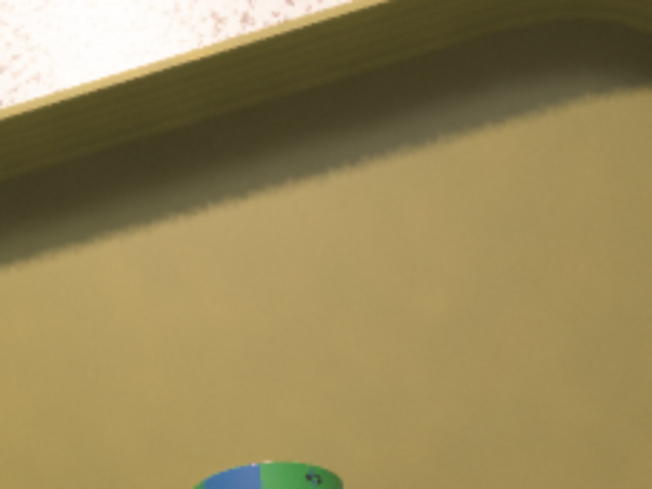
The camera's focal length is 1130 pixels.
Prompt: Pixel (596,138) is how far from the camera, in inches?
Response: 12 inches

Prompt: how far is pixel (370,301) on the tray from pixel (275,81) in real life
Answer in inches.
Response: 3 inches

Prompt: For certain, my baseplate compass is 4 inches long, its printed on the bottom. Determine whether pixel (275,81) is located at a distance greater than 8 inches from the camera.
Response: Yep

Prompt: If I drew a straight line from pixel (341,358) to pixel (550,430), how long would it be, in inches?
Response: 2 inches

